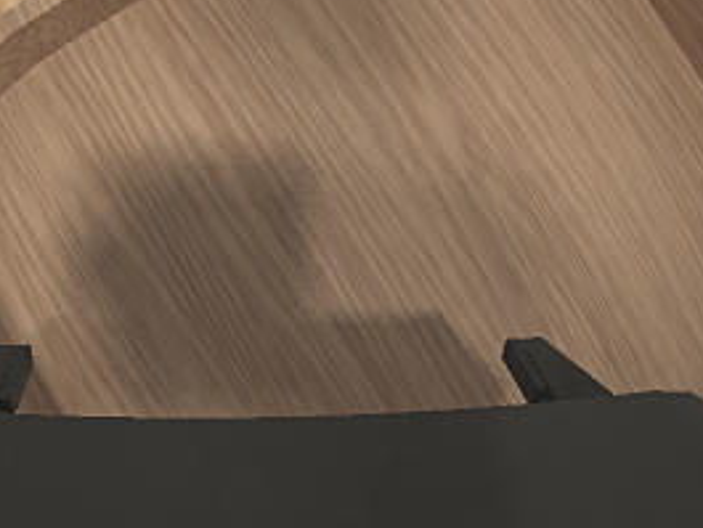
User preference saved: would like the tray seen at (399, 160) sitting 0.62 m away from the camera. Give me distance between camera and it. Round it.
0.21 m
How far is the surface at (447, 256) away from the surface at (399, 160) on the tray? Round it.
0.03 m
